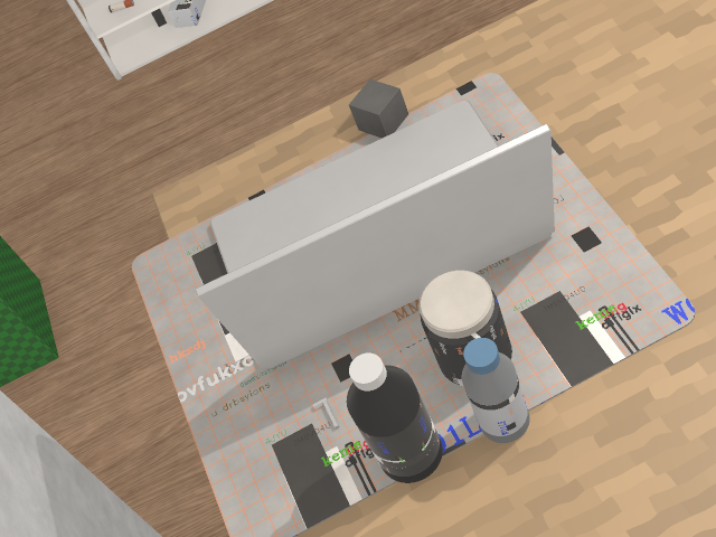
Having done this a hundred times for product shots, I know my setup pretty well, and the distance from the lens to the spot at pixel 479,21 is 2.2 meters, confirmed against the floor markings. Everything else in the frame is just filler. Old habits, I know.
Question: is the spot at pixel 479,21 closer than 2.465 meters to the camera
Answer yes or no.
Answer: yes

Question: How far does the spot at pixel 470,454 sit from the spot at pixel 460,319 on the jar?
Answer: 0.11 meters

